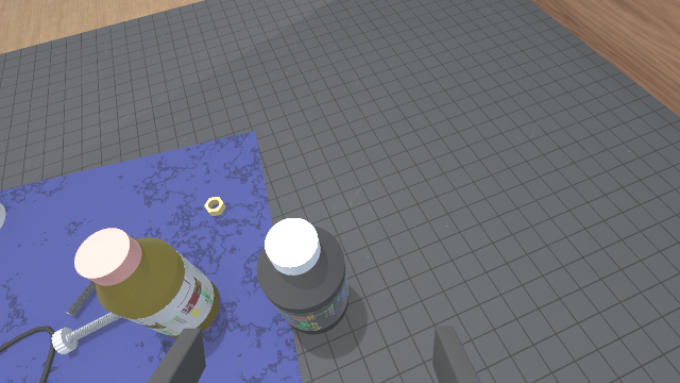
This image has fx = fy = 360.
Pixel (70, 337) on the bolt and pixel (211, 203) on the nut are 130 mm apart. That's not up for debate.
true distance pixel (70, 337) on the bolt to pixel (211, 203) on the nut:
130 mm
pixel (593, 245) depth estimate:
267 mm
